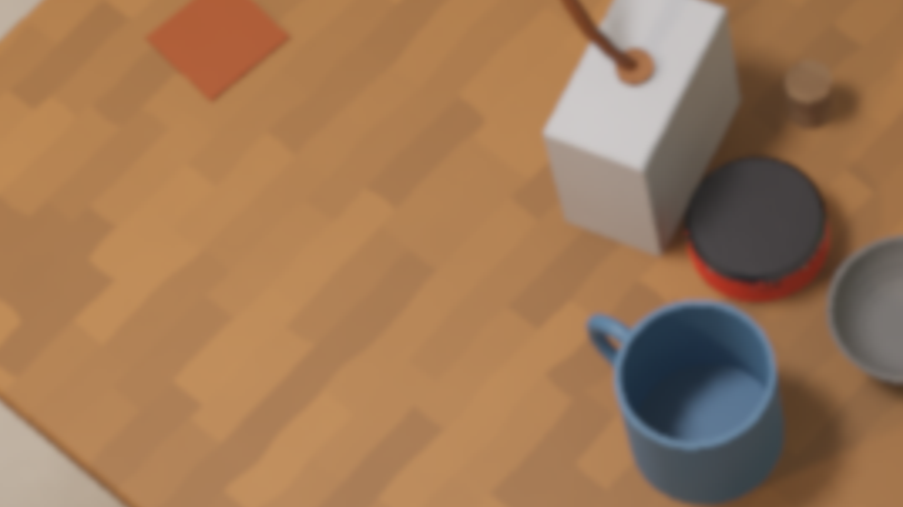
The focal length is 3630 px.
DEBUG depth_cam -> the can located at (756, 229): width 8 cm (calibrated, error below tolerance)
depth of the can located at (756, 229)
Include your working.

Actual size = 8.0 cm (as stated)
Edge pixels: (686, 228), (827, 228)
Apparent size = 827 - 686 = 141 px
Depth = focal length * actual size / apparent size = 3630 * 8.0 / 141 = 206.0 cm
